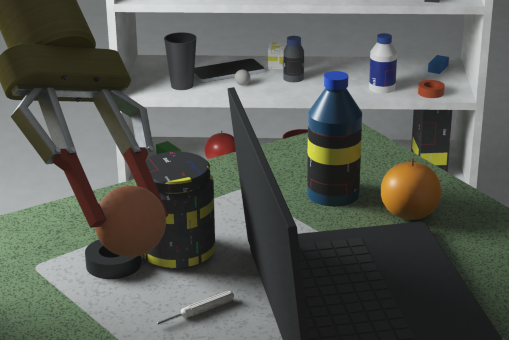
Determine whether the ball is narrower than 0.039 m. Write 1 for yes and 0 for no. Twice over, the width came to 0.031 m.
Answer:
1
